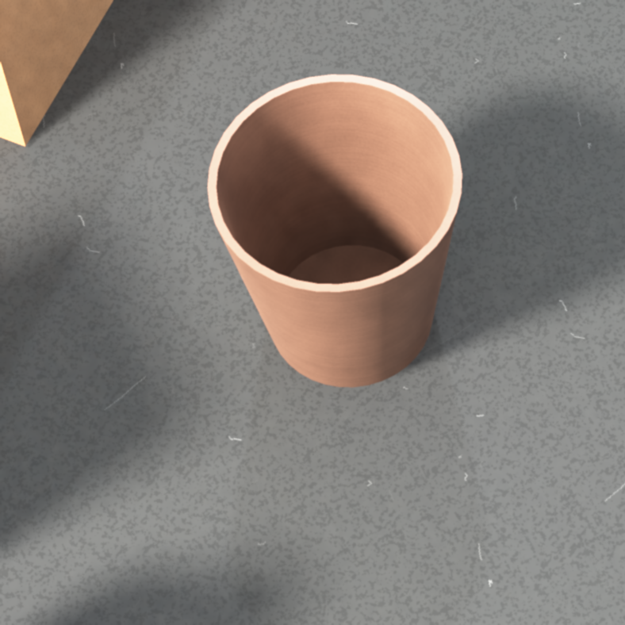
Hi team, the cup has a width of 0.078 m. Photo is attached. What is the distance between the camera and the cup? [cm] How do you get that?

True size ≈ 7.8 cm (as stated)
Endpoints: (242, 278), (461, 169)
Apparent size = √((461 − 242)² + (278 − 169)²) = 245 px
Focal length ≈ 2830 px
Distance from the camera = focal length × true size ÷ apparent size = 2830 × 7.8 ÷ 245 = 90.1 cm
